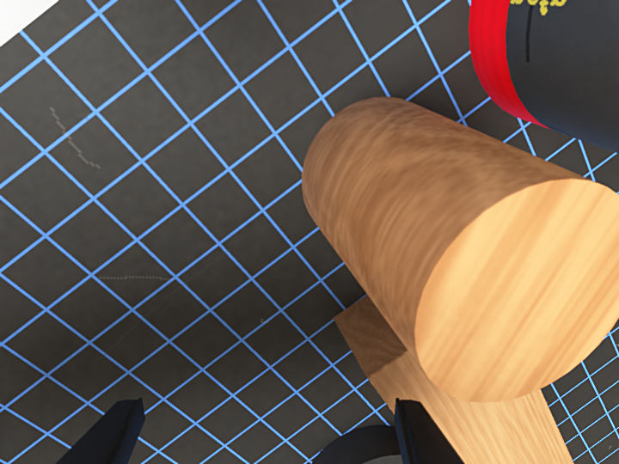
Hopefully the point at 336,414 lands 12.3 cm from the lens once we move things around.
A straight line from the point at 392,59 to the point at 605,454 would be 20.7 cm long.
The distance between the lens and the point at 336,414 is 17 cm.
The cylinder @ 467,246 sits 7.3 cm from the camera.
